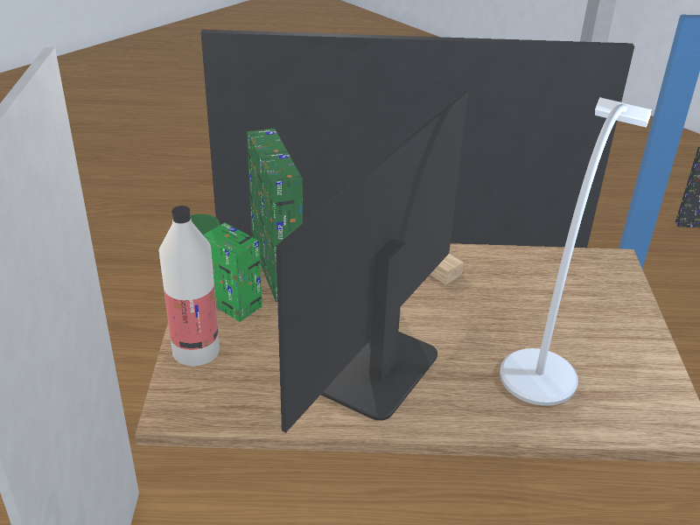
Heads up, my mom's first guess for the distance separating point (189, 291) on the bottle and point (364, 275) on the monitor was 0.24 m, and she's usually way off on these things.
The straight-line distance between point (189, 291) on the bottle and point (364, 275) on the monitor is 0.31 m.
